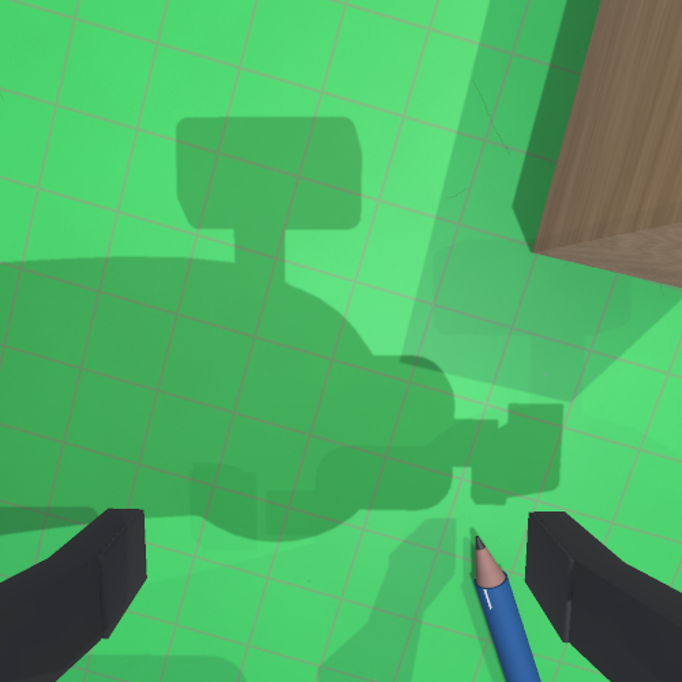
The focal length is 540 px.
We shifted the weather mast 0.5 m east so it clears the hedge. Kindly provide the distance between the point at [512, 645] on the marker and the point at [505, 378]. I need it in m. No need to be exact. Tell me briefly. That's roughly 0.09 m.
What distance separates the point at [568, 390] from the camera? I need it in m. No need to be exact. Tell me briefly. Its depth is about 0.17 m.
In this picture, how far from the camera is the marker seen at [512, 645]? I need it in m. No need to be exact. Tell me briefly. 0.17 m, roughly.
